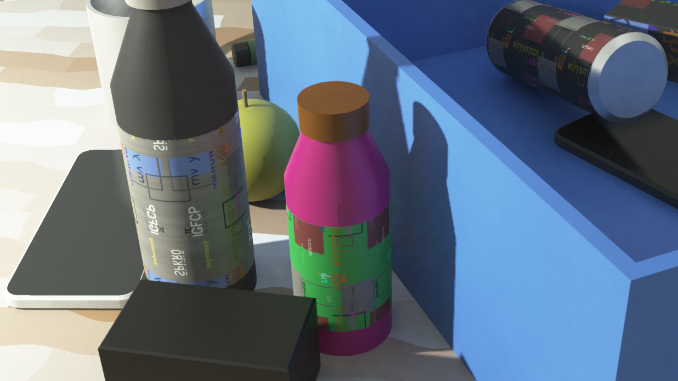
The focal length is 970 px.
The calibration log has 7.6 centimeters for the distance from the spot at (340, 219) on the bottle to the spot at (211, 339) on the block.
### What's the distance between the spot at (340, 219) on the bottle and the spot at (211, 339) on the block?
I get 7.6 centimeters.

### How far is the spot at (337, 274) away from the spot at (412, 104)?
I get 8.5 centimeters.

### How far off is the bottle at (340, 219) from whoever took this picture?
The depth is 42.4 centimeters.

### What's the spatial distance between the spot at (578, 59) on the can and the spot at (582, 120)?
Straight line: 6 centimeters.

